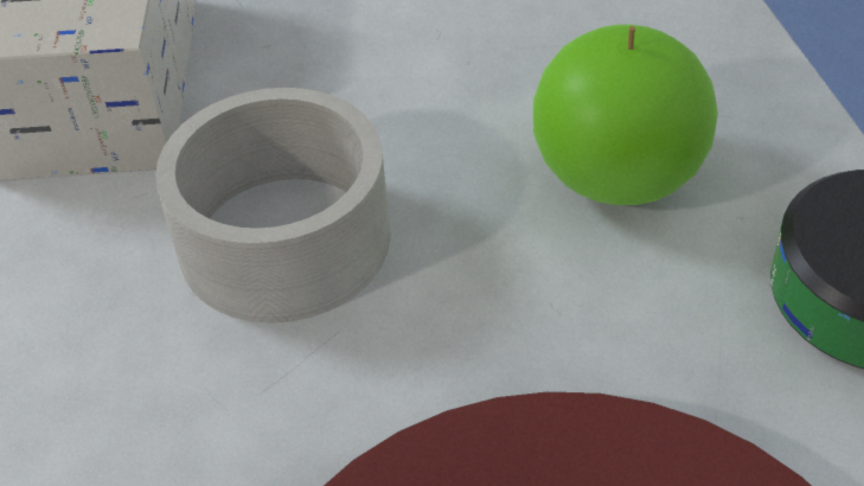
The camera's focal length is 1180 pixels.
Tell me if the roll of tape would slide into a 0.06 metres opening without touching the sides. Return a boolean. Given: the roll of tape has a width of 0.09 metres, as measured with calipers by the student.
false
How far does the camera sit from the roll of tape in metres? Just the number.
0.54
